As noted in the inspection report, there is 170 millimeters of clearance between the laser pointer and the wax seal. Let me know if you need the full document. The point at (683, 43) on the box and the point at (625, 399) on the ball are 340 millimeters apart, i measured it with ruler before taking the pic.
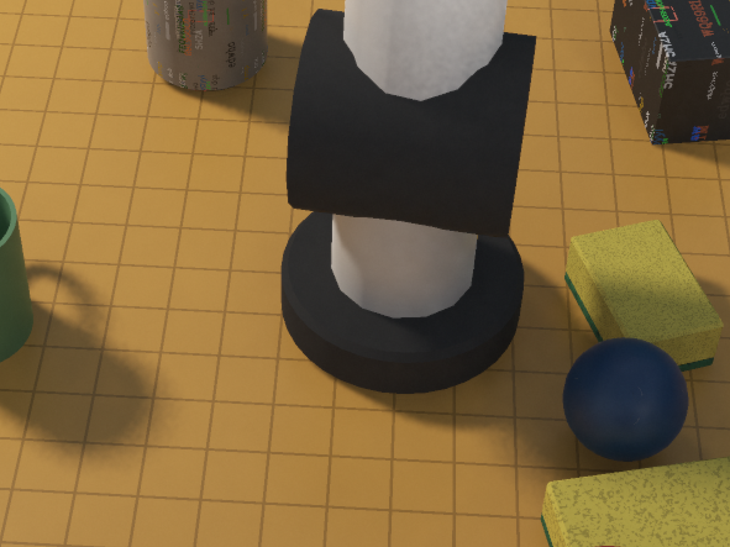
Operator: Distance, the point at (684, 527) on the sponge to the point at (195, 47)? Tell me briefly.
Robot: I get 537 millimeters.
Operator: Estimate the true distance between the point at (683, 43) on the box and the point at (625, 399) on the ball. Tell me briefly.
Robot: From what you told me, 340 millimeters.
